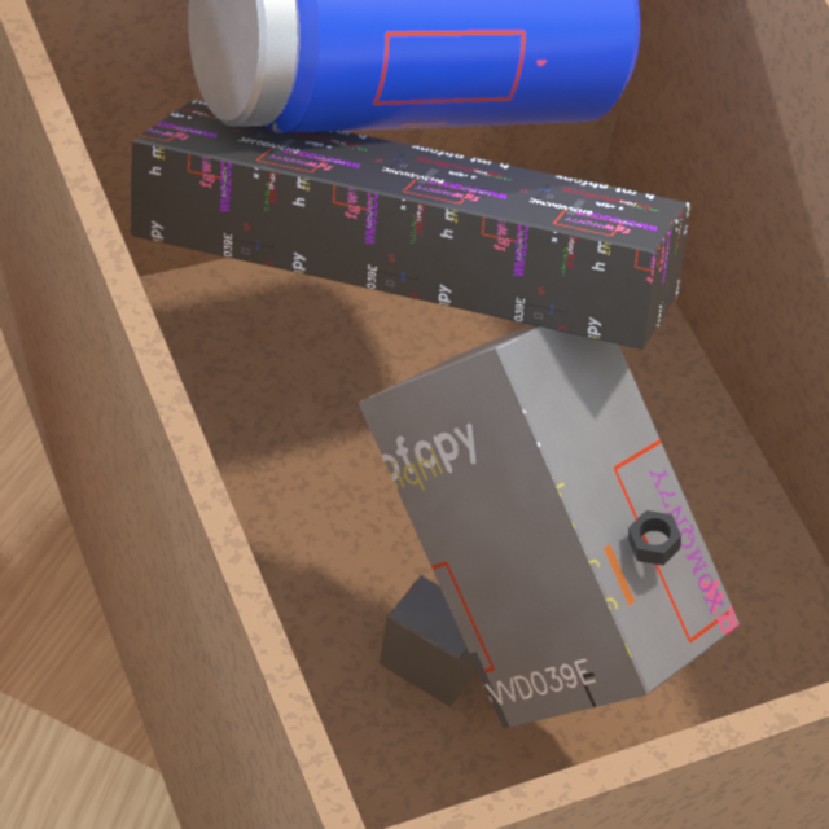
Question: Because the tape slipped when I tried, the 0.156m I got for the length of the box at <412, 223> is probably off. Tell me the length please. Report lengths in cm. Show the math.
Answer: Depth ~ 76.2 cm
Edges: (131, 164), (679, 279)
Apparent span = sqrt((679 - 131)**2 + (279 - 164)**2) = 560 px
Focal length ~ 2170 px
Real span = depth * apparent span / focal length = 76.2 * 560 / 2170 = 19.7 cm
